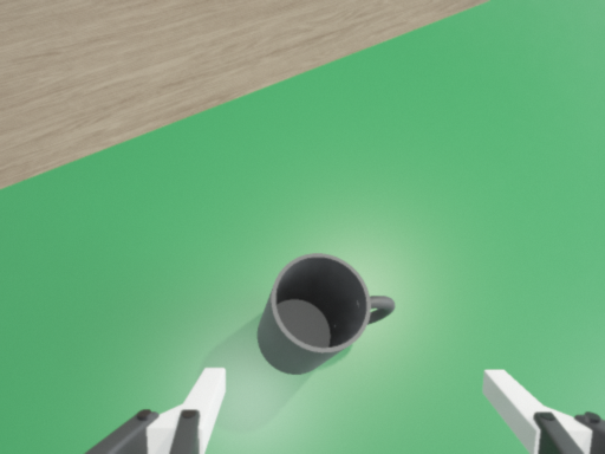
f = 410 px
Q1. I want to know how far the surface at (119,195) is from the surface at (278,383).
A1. 9.5 inches.

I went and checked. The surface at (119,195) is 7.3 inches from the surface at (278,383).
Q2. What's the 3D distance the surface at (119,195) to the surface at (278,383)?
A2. 7.3 inches.

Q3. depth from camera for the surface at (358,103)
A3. 16.3 inches.

